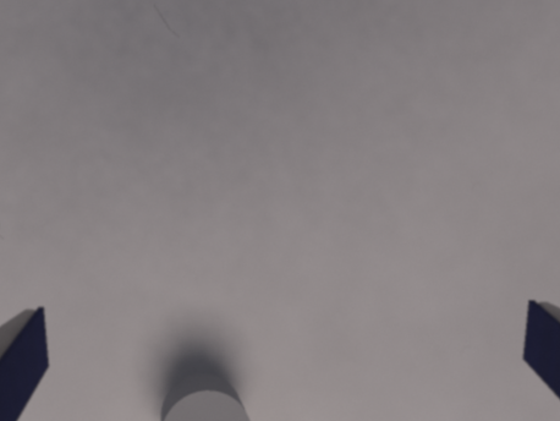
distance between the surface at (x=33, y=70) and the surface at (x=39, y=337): 18.2 cm
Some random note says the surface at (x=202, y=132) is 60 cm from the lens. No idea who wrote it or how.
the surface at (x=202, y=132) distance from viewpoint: 28.4 cm
